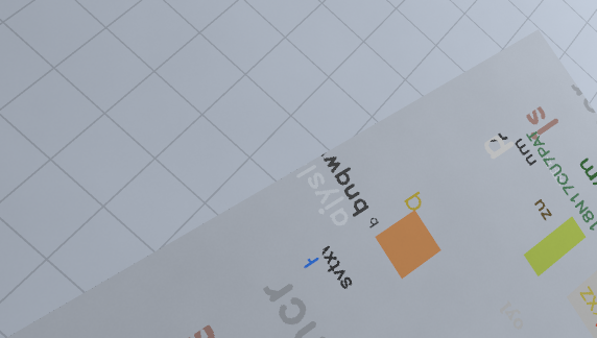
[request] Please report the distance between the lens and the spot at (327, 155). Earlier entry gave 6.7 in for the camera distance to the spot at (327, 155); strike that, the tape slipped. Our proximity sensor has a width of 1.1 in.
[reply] 7.6 in
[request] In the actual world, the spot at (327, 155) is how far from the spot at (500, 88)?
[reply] 3.6 in
